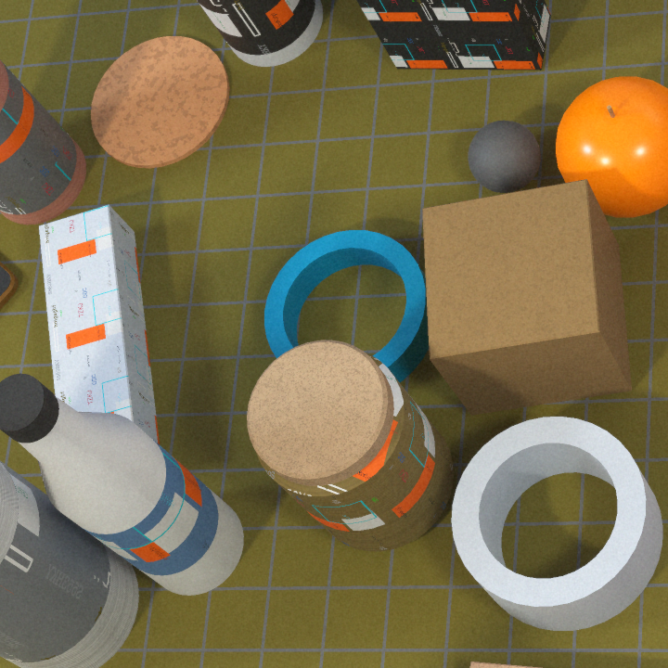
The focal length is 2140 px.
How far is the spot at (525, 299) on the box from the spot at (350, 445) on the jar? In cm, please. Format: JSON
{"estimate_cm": 12.8}
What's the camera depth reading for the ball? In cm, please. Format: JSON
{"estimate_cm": 124.1}
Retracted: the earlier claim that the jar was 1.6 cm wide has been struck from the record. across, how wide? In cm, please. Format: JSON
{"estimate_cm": 8.1}
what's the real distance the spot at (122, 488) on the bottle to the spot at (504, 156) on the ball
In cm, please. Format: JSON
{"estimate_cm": 30.5}
